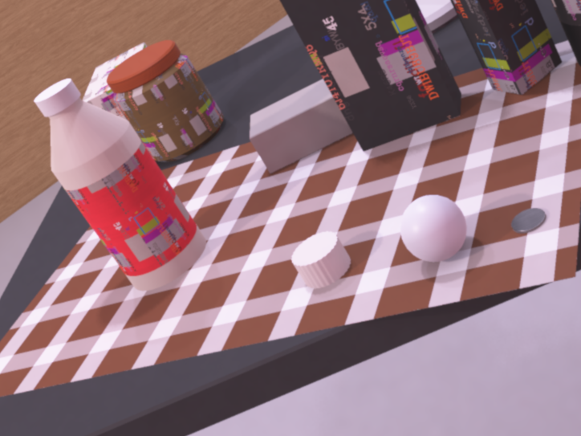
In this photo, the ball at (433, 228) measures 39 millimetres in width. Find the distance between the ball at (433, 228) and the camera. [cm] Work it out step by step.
Actual size ≈ 3.9 cm (your figure)
Endpoints: (400, 228), (466, 228)
Apparent size = 466 - 400 = 66 px
Focal length ≈ 930 px
Distance = focal length · actual size / apparent size = 930 · 3.9 / 66 = 55.0 cm
